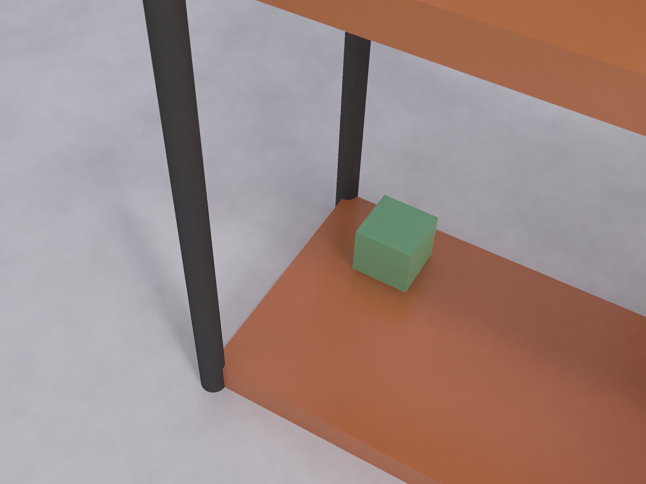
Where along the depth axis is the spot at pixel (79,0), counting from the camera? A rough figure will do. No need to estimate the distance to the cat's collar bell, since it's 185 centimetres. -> ~71 centimetres.
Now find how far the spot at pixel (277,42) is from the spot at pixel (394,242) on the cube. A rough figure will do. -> ~28 centimetres.
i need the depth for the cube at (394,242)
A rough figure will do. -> ~46 centimetres.
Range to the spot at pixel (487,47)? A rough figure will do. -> ~23 centimetres.
